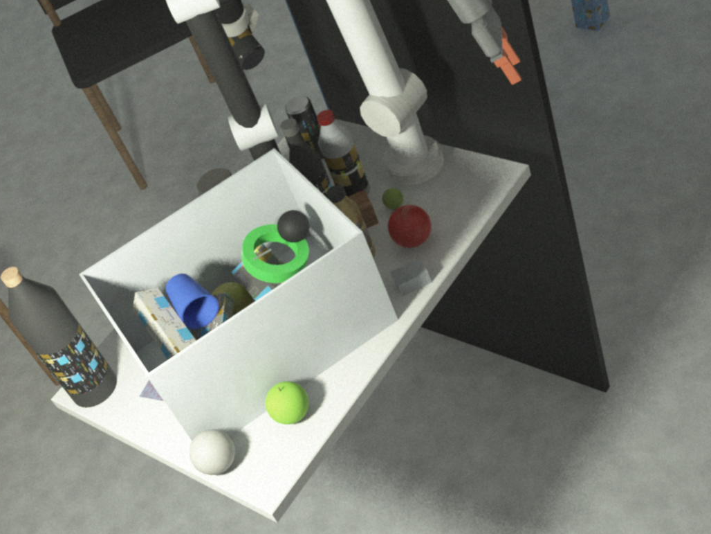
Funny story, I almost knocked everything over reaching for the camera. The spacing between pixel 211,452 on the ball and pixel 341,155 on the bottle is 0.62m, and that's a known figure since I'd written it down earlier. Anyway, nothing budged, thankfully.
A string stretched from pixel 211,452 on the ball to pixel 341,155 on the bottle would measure 0.62m.
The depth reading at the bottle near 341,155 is 2.09m.
